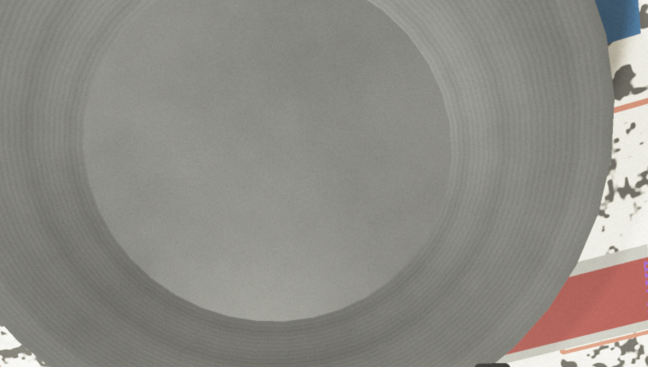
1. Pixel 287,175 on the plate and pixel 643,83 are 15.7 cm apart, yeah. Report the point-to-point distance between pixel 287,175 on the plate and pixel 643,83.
15.7 cm
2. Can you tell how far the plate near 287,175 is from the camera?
21.3 cm
